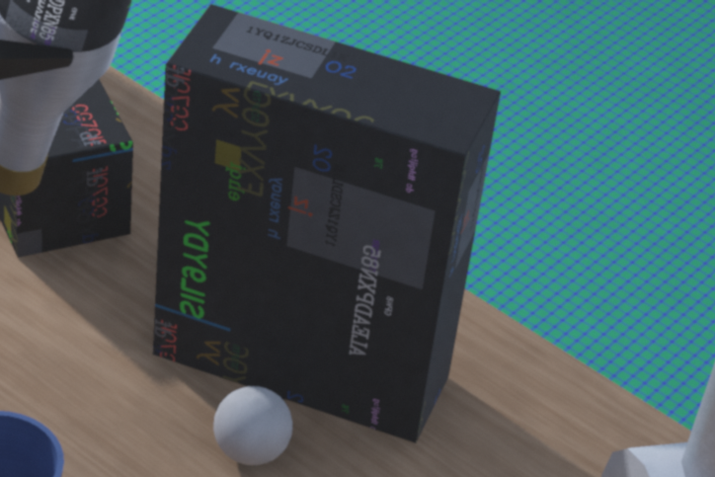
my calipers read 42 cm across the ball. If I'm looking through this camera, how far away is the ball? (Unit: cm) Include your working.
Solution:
42 cm can't be right, so I'll go by the picture.
True span ≈ 4.2 cm
Endpoints: (213, 425), (291, 425)
Span in the image = 291 - 213 = 78 px
Focal length ≈ 2130 px
Depth = focal length × true span / span in the image = 2130 × 4.2 / 78 = 114.7 cm
